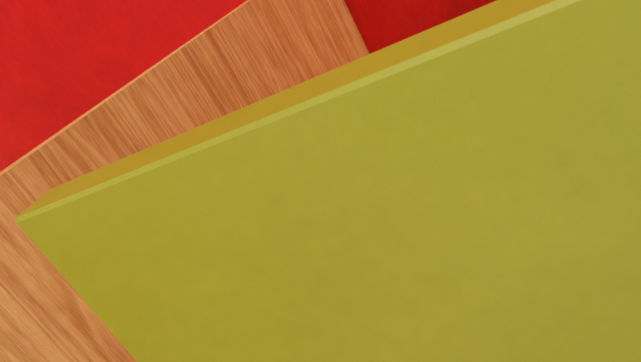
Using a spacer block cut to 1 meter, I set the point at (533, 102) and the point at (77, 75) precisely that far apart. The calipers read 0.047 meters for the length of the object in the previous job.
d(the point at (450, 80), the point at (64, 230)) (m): 0.143
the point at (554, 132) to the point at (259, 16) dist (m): 0.462
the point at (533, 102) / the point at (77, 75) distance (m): 1
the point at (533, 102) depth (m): 0.122
